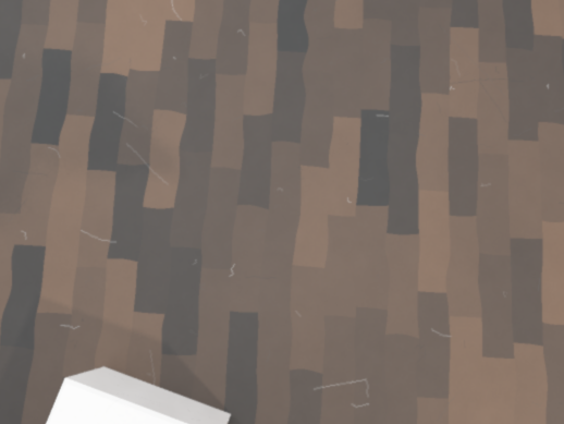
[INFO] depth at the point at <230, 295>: 9.7 in.
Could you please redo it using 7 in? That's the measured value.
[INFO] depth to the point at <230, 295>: 7 in.
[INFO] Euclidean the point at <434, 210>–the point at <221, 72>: 3.6 in.
